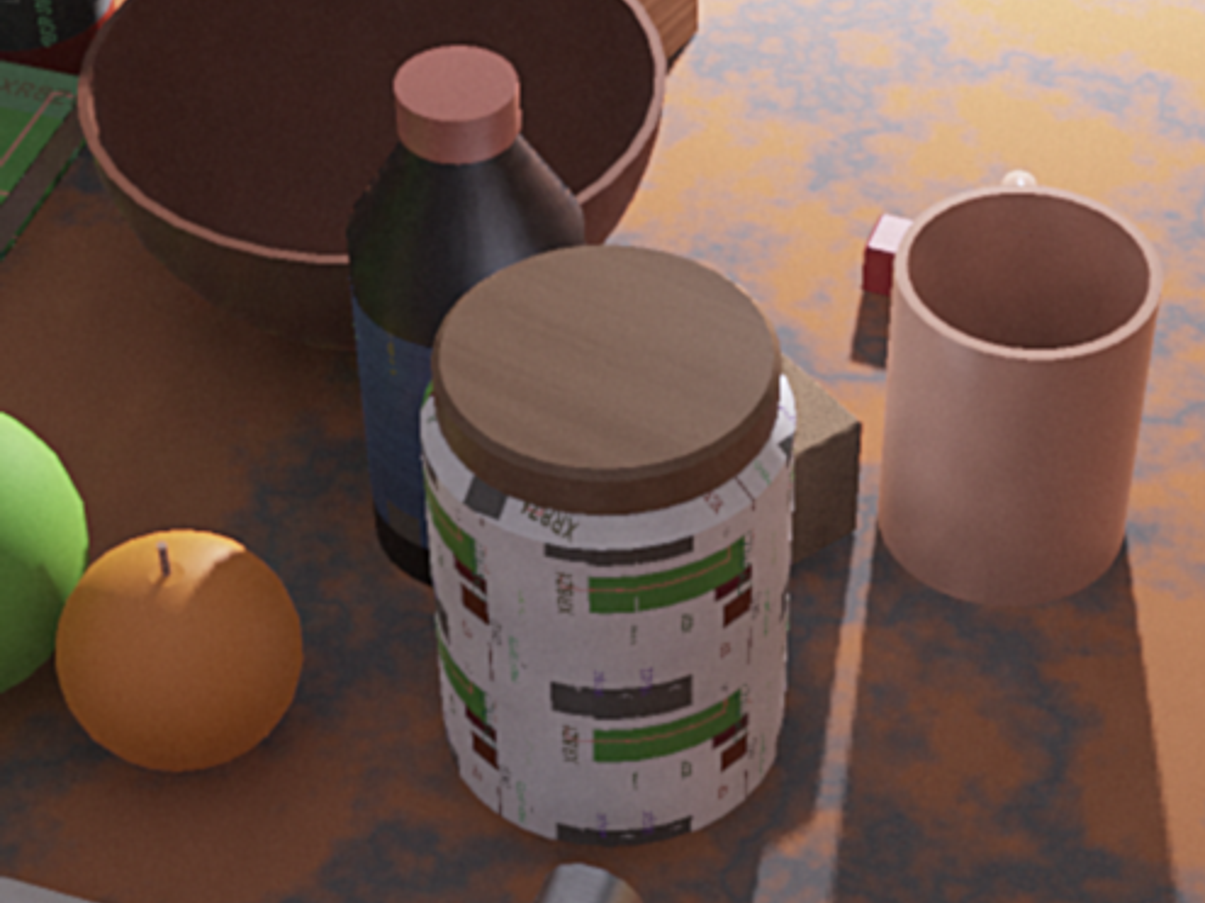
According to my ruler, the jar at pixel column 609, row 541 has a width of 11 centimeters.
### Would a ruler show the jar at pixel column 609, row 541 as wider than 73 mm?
yes

